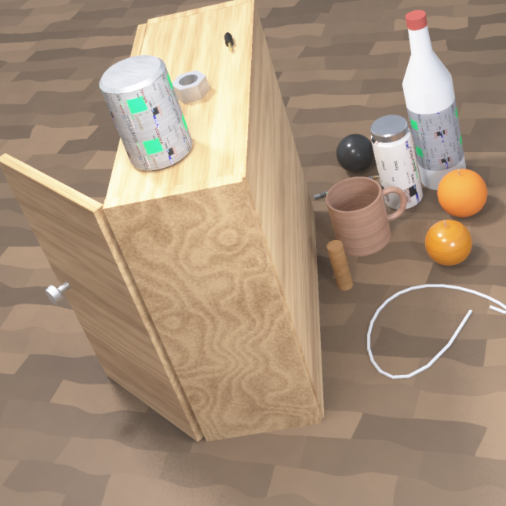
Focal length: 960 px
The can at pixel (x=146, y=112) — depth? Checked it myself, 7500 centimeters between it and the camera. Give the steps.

7500 centimeters can't be right, so I'll go by the picture.
Real size ≈ 7.2 cm
Endpoints: (115, 124), (178, 101)
Apparent size = √((178 − 115)² + (124 − 101)²) = 67 px
Depth = focal length × real size ÷ apparent size = 960 × 7.2 ÷ 67 = 103.2 cm
